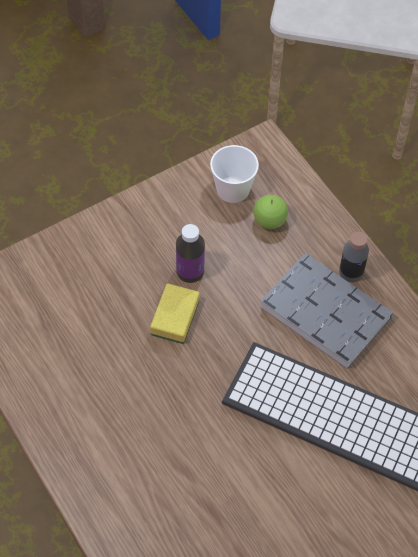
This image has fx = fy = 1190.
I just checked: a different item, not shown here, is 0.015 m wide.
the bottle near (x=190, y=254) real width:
0.05 m.
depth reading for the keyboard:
2.04 m.
